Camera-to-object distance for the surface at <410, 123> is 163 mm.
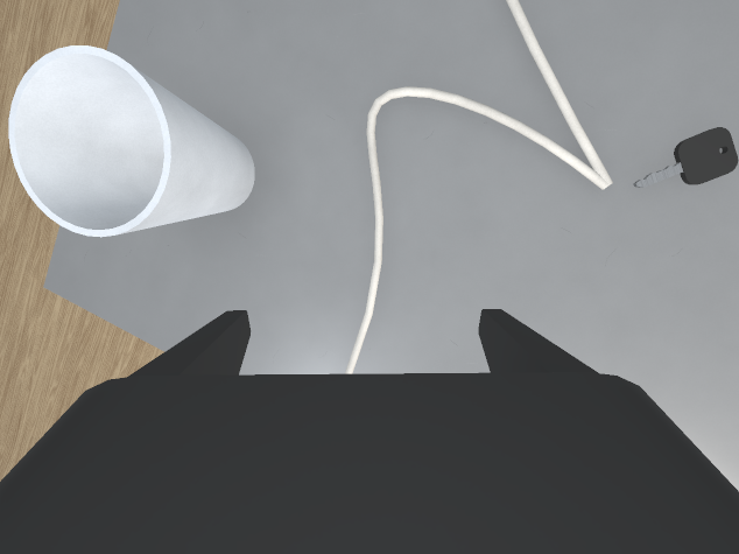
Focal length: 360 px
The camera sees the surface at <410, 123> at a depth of 163 mm.
